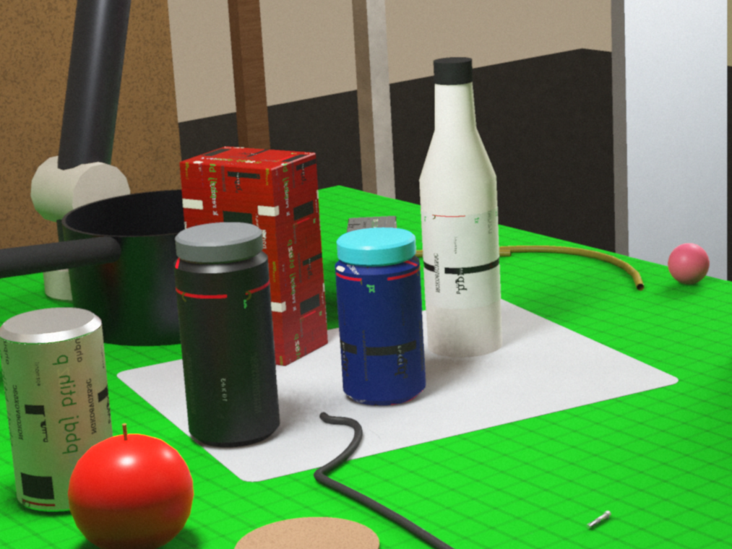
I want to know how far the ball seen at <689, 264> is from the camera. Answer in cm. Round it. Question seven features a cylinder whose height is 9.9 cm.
155
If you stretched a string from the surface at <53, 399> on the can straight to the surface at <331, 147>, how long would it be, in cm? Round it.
482
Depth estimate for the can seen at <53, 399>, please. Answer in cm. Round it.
112
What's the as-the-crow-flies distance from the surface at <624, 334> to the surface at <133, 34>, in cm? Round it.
187
